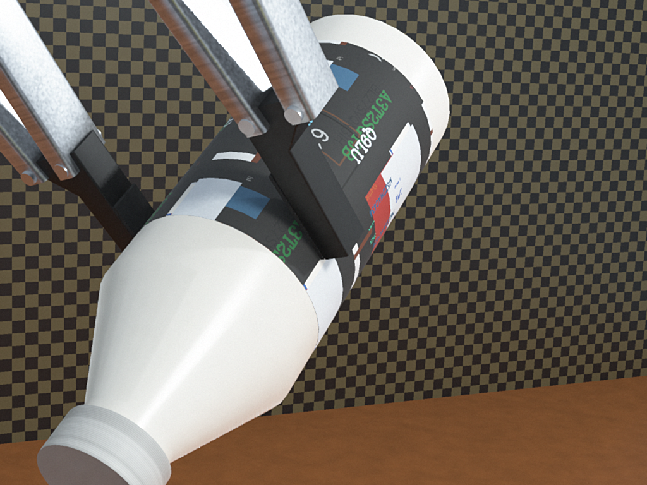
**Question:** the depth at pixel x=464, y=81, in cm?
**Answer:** 346.9 centimetres

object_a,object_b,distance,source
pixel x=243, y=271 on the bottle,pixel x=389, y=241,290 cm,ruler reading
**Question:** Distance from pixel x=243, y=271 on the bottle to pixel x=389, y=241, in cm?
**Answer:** 290 centimetres

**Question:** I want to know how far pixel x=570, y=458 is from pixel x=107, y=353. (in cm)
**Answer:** 276.1 centimetres

